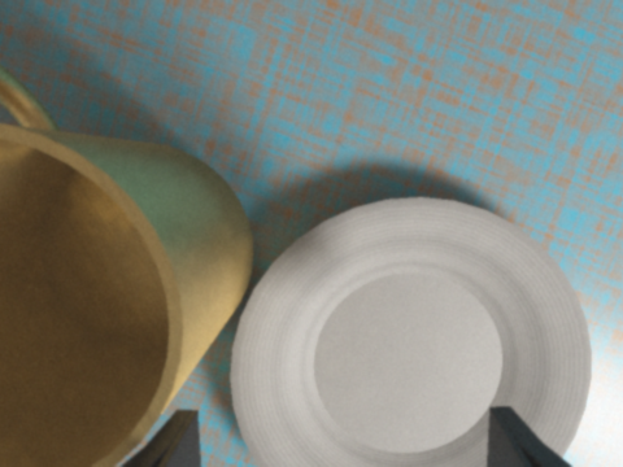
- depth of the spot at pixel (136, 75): 18.7 centimeters
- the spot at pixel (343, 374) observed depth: 19.5 centimeters
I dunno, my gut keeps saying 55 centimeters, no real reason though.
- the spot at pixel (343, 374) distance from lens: 19.5 centimeters
